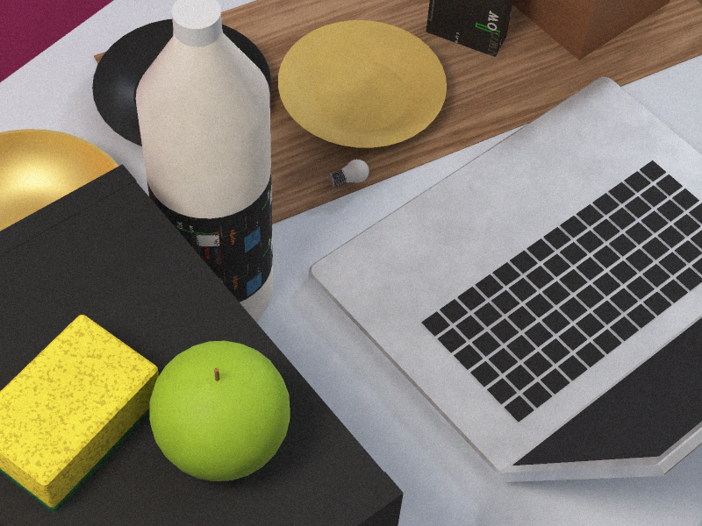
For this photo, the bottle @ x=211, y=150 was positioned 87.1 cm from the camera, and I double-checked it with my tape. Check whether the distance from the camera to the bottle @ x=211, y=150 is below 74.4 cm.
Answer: no
